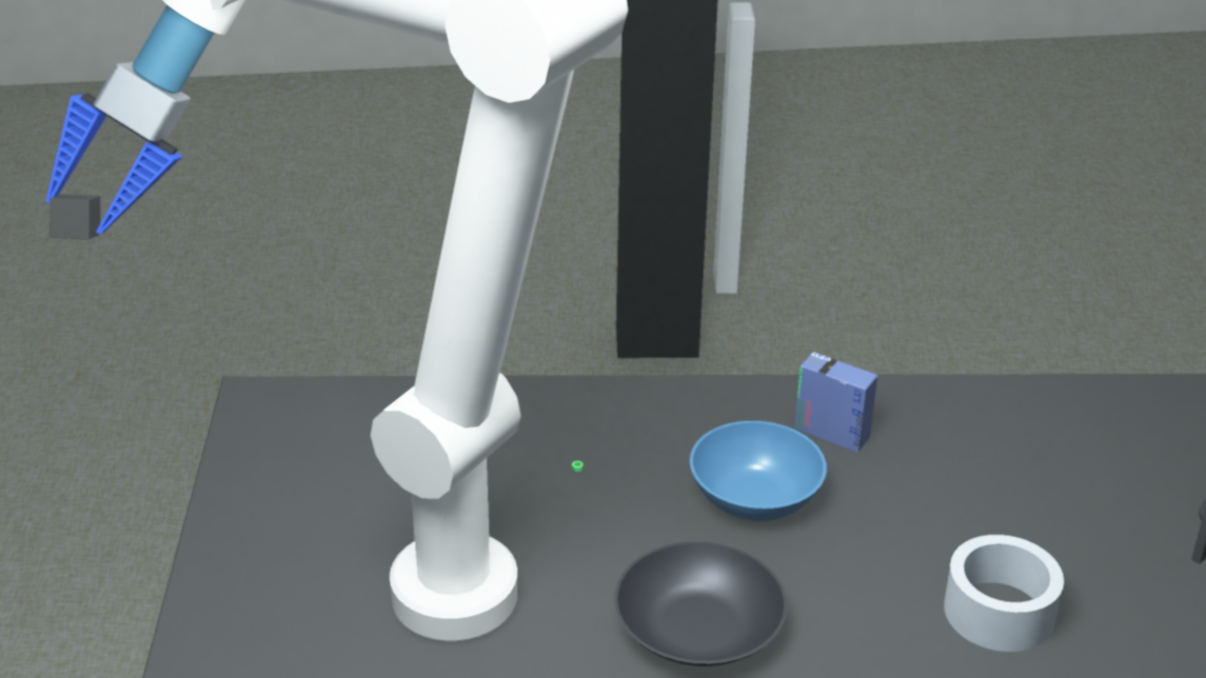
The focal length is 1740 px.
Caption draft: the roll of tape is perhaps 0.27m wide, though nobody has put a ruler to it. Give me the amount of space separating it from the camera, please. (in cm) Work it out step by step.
Real span ≈ 9.5 cm
Opposite edges: (948, 582), (1057, 604)
Span in pixels = √((1057 − 948)² + (604 − 582)²) = 111 px
Distance from the camera = focal length × real span / span in pixels = 1740 × 9.5 / 111 = 148.9 cm
